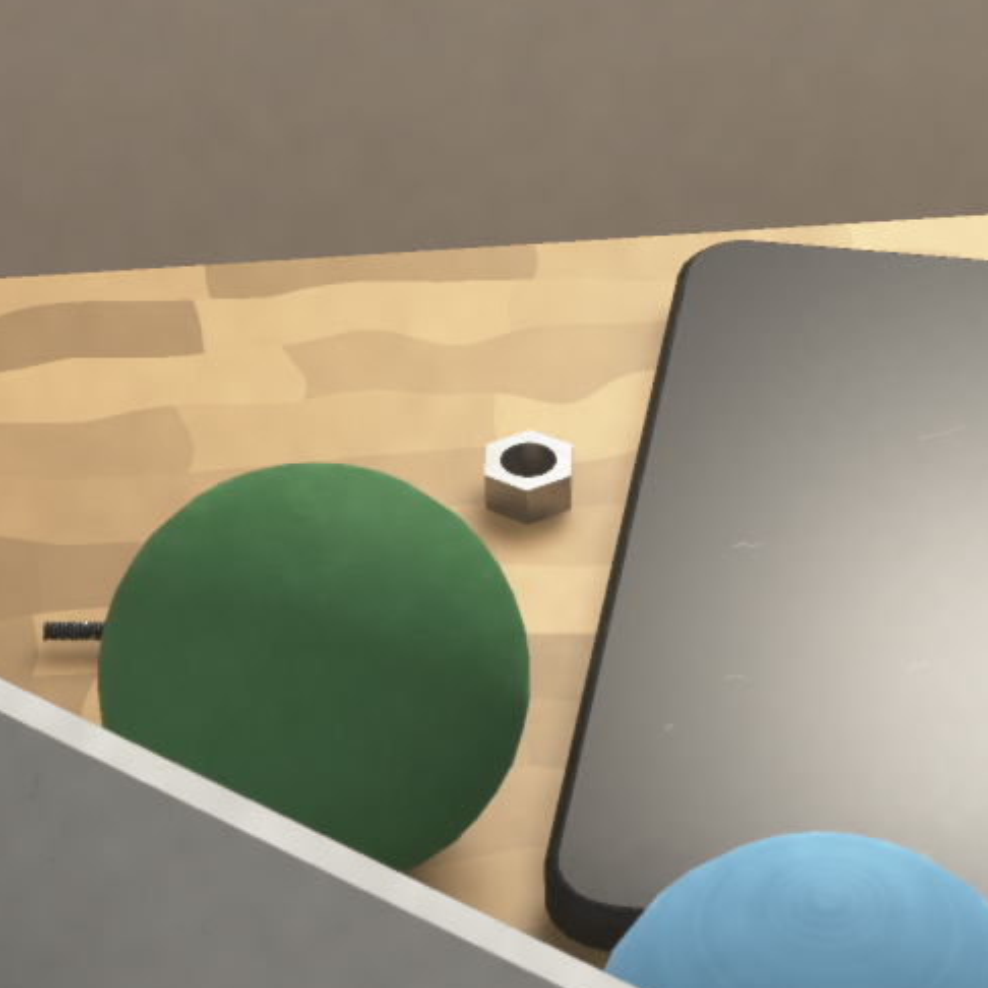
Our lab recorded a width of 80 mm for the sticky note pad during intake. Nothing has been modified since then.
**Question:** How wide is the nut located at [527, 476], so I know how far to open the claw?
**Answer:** 13 mm

